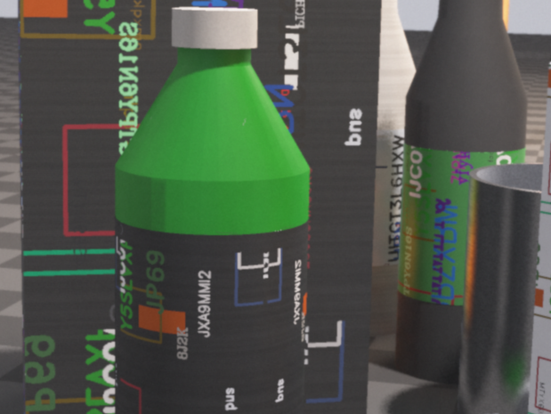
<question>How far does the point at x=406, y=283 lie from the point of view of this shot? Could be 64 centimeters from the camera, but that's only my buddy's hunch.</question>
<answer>That's 63.1 centimeters.</answer>
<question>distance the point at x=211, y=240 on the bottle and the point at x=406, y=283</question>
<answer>My estimate is 22.5 centimeters.</answer>
